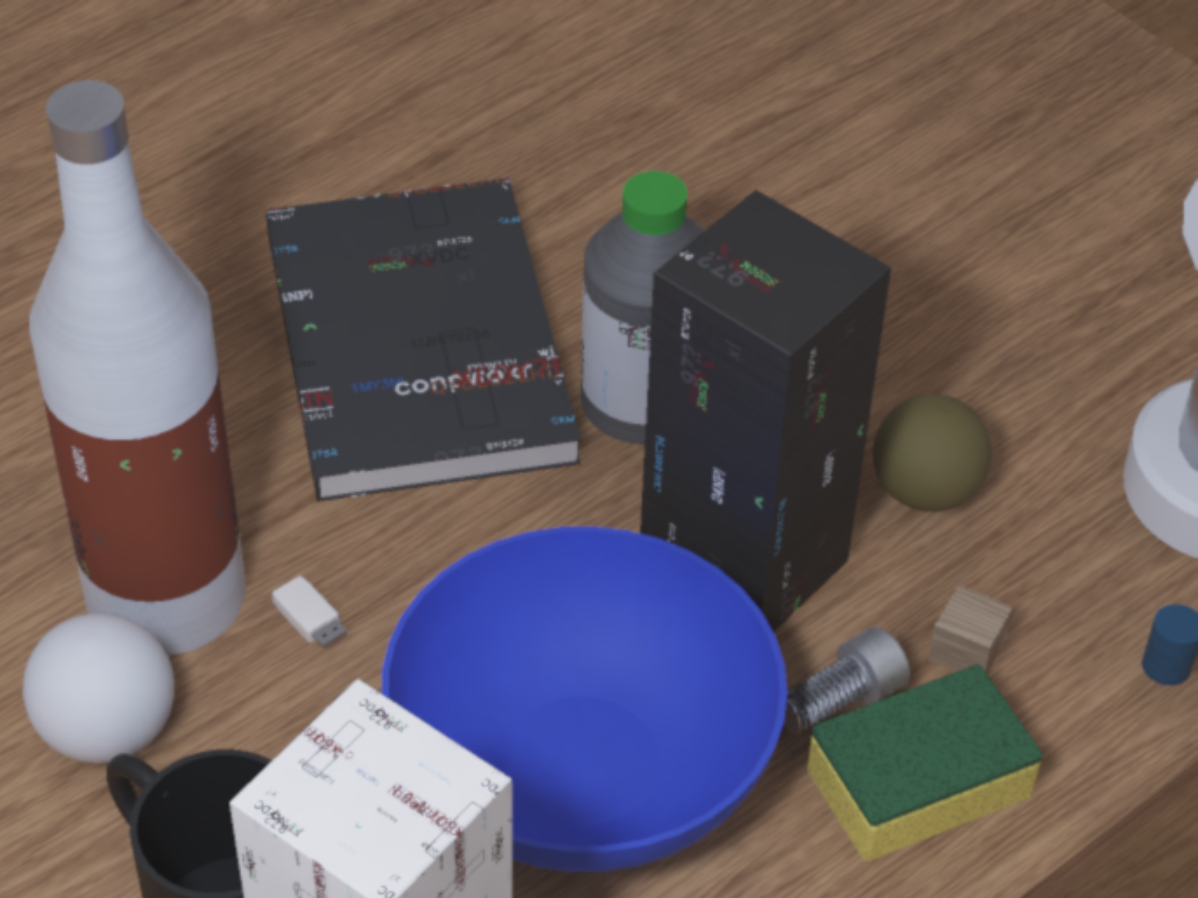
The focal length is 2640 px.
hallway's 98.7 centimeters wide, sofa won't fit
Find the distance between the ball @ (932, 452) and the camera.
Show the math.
Real span ≈ 5.6 cm
Endpoints: (872, 453), (991, 453)
Apparent span = 991 - 872 = 119 px
Distance from the camera = focal length · real span / apparent span = 2640 · 5.6 / 119 = 124.2 cm
